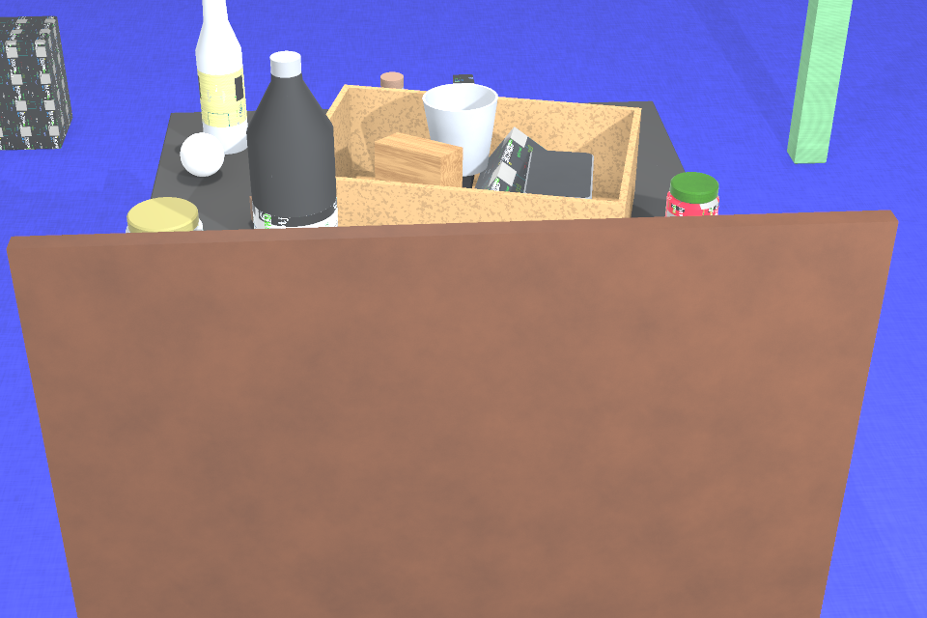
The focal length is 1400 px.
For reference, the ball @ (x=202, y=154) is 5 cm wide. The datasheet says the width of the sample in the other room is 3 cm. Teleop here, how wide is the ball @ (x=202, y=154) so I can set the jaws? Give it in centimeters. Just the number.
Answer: 5
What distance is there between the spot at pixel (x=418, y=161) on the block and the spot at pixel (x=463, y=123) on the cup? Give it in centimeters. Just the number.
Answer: 7
